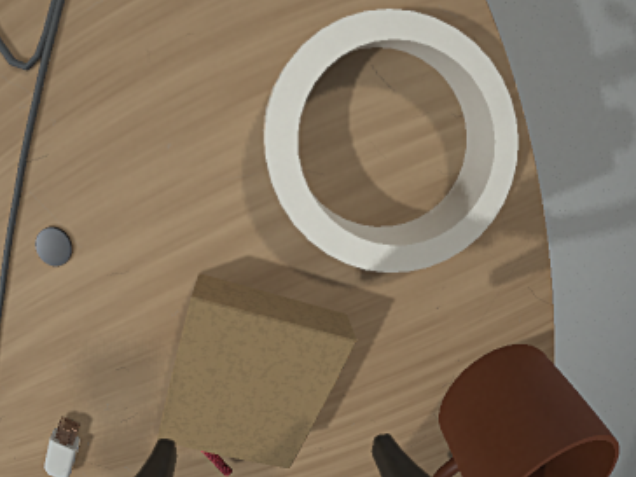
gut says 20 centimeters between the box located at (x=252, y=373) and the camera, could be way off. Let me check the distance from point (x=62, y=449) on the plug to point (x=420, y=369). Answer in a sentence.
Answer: Measured in 3D, the distance from point (x=62, y=449) on the plug to point (x=420, y=369) is 20.9 centimeters.
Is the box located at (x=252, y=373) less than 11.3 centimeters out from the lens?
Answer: nope
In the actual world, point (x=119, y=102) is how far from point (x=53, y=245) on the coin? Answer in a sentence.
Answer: In the real scene, point (x=53, y=245) on the coin and point (x=119, y=102) are separated by 7.1 centimeters, point to point.
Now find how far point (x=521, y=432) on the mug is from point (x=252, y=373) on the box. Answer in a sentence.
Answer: The Euclidean distance from point (x=252, y=373) on the box to point (x=521, y=432) on the mug measures 12.6 centimeters.
